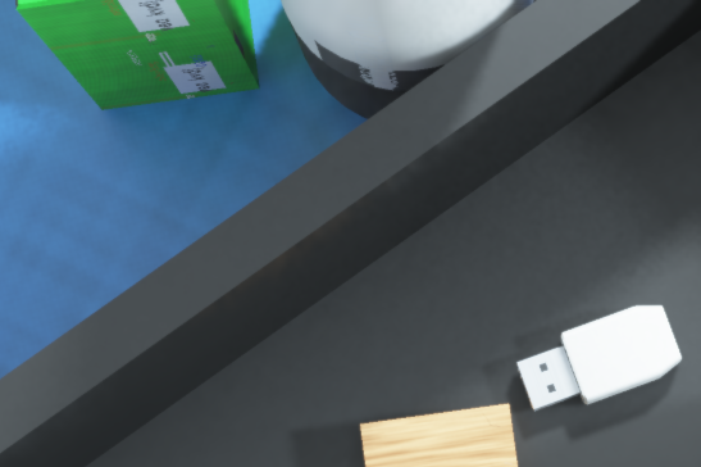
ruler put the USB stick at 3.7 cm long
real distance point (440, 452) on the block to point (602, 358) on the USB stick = 4.4 cm
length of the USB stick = 3.7 cm
